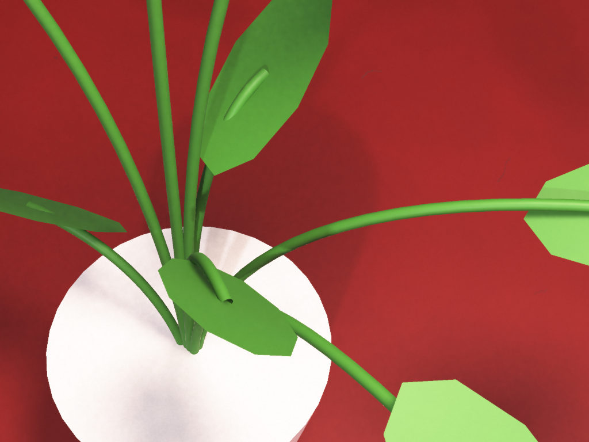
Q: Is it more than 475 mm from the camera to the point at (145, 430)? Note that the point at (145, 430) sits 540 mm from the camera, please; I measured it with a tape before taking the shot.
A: yes
